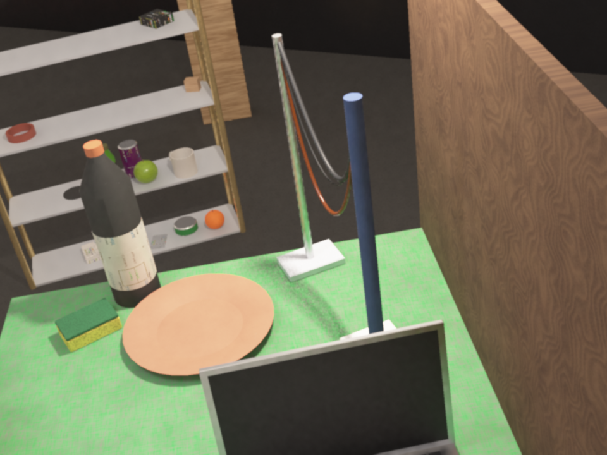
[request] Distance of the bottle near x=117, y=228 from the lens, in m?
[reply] 1.352m from the camera.
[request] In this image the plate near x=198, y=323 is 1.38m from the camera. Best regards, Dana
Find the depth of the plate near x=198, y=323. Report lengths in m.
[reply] It's 1.38m, as stated.
